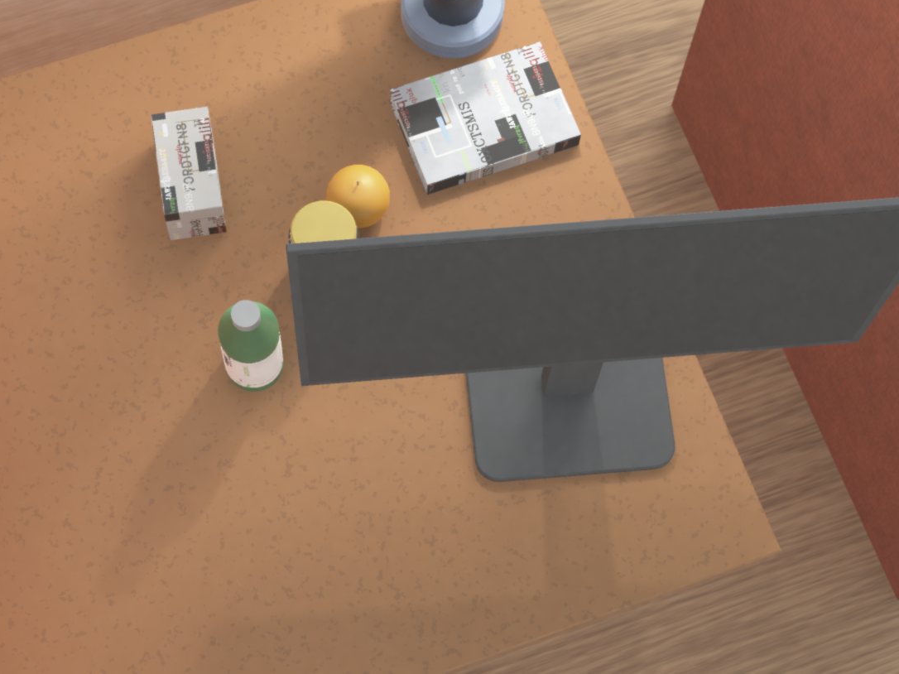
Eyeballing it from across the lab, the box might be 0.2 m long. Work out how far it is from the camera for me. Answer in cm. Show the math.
Real size ≈ 14.2 cm
Edge pixels: (179, 111), (197, 235)
Size in pixels = √((197 − 179)² + (235 − 111)²) = 125 px
Focal length ≈ 1920 px
Distance = focal length × real size ÷ size in pixels = 1920 × 14.2 ÷ 125 = 218.1 cm
